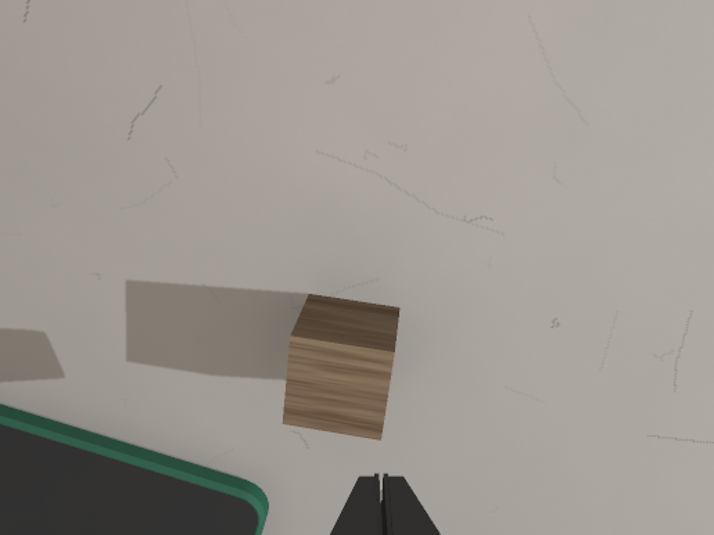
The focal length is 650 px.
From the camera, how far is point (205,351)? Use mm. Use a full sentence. The distance between the lens and point (205,351) is 202 millimeters.
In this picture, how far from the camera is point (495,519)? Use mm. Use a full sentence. Measured from the camera, point (495,519) is 213 millimeters away.
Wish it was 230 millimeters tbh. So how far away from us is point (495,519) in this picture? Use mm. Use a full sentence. Point (495,519) is at a depth of 213 millimeters.
